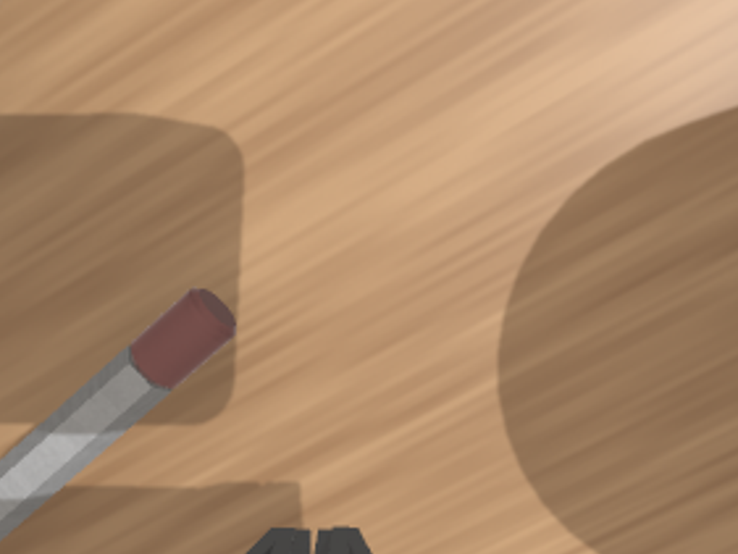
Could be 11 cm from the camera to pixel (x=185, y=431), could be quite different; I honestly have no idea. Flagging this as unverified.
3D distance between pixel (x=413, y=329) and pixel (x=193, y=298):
3.1 cm
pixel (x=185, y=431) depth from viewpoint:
12.7 cm
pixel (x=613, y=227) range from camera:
11.6 cm
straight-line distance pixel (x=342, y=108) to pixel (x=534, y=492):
6.2 cm
